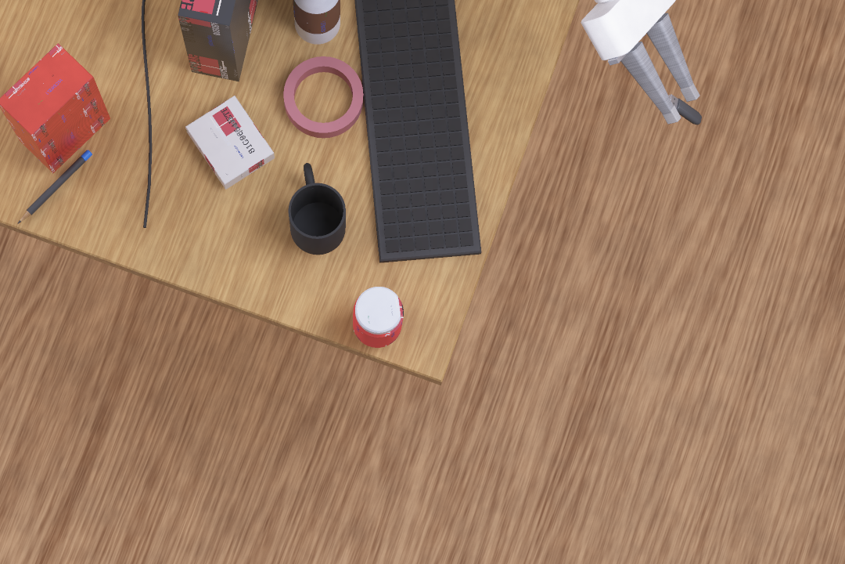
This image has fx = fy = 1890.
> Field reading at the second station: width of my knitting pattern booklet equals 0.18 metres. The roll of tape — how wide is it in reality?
Approximately 0.1 metres.
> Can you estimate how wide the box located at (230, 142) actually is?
Close to 0.08 metres.
